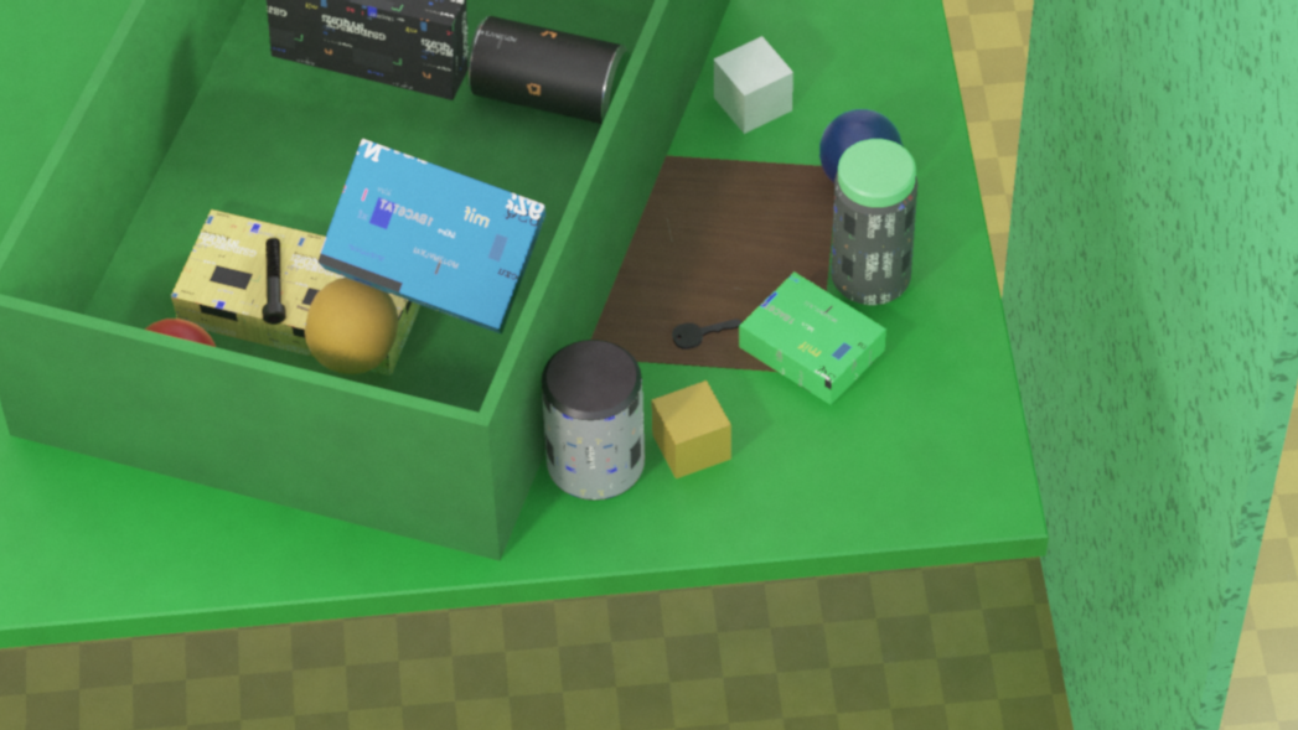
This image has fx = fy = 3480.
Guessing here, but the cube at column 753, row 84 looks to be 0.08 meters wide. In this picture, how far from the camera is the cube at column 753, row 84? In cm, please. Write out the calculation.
Real span ≈ 6.5 cm
Opposite edges: (718, 102), (788, 67)
Apparent span = √((788 - 718)² + (102 - 67)²) = 78 px
Distance = focal length × real span / apparent span = 3480 × 6.5 / 78 = 290.0 cm
